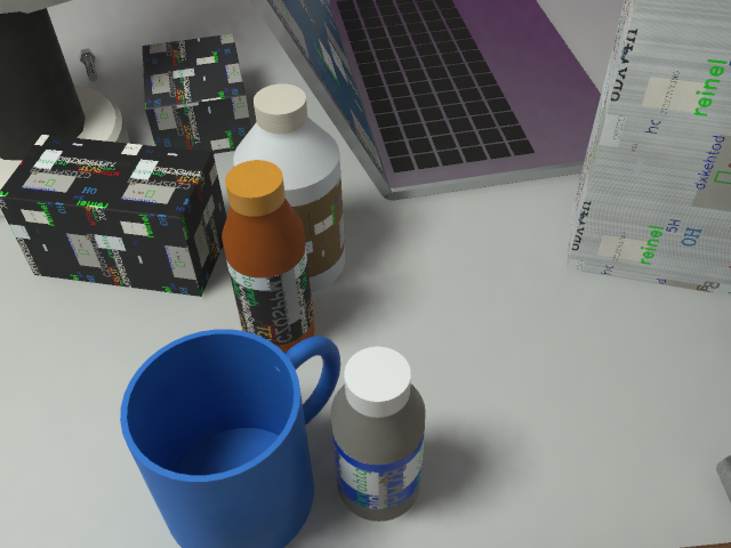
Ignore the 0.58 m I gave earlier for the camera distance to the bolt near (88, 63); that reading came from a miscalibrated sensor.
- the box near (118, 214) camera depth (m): 0.466
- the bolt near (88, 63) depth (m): 0.69
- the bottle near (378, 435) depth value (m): 0.348
